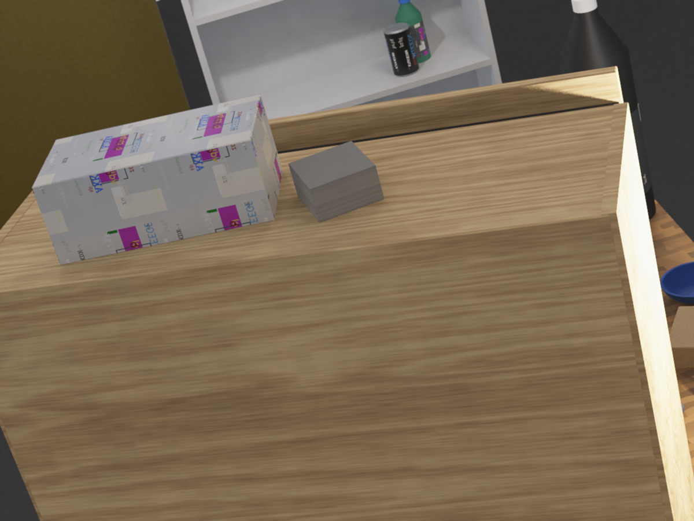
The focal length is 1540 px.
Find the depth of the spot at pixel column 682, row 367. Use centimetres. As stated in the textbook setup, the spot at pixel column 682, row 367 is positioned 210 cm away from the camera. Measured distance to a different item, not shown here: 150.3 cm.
210
